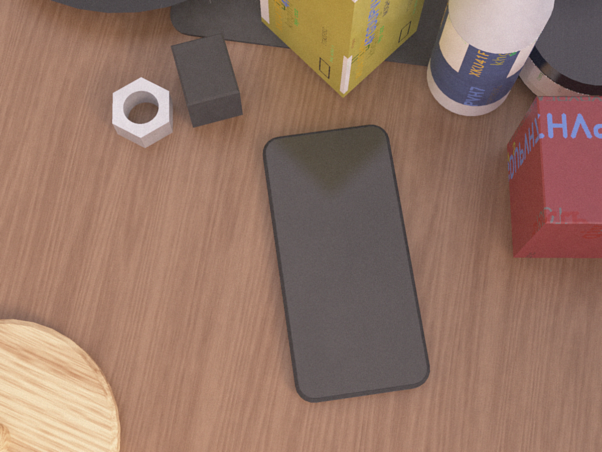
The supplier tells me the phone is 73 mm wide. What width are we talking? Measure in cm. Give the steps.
True size ≈ 7.3 cm (as stated)
Answer: 7.3 cm
